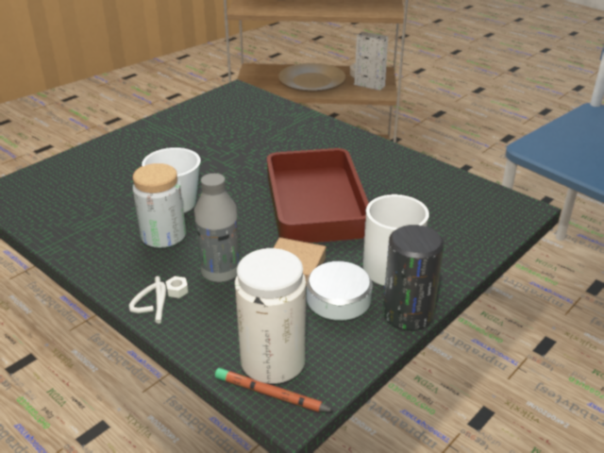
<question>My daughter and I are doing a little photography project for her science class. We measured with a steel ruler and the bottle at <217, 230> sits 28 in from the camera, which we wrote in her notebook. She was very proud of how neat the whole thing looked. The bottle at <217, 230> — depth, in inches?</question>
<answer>28 in</answer>
